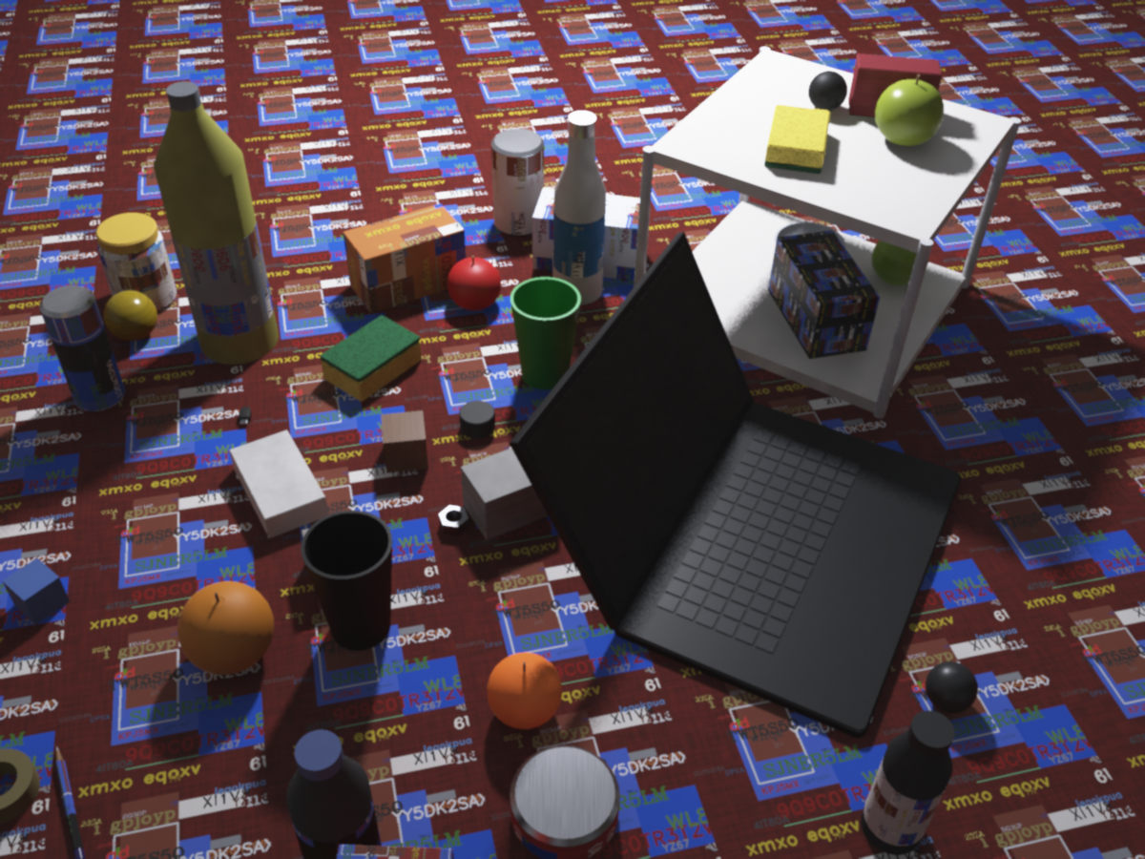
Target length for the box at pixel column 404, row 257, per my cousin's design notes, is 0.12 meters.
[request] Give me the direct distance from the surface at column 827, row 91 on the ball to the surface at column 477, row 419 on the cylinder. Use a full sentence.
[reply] A string stretched from the surface at column 827, row 91 on the ball to the surface at column 477, row 419 on the cylinder would measure 0.52 meters.
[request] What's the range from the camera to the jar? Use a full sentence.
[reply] The scene depth at the jar is 1.3 meters.
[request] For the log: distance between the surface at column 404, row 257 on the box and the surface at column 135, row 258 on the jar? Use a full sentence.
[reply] The distance from the surface at column 404, row 257 on the box to the surface at column 135, row 258 on the jar is 0.3 meters.
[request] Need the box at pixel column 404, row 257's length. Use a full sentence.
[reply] The span of the box at pixel column 404, row 257 along its longest direction is 0.14 meters.
